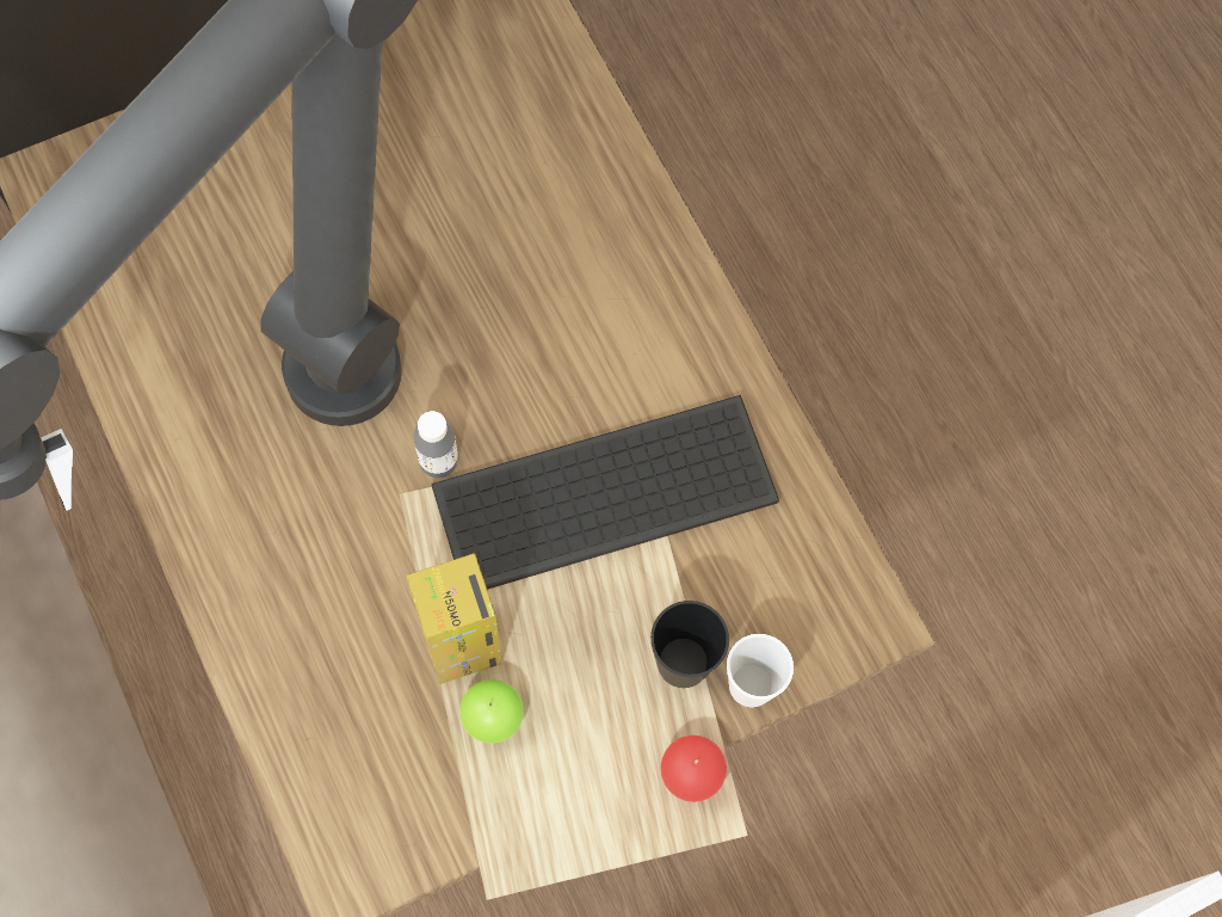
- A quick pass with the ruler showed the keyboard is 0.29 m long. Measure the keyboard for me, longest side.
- 0.29 m
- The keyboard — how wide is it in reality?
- ~0.11 m
